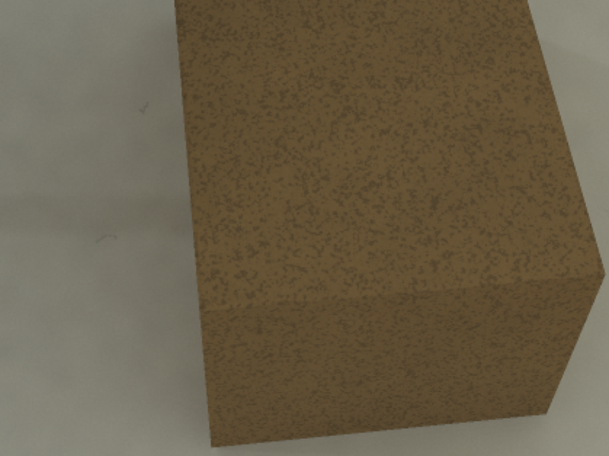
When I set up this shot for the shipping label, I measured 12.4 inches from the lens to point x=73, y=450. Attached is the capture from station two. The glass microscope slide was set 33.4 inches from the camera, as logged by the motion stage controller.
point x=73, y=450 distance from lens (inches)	12.4
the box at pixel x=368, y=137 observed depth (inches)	11
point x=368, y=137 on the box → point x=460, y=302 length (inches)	1.6
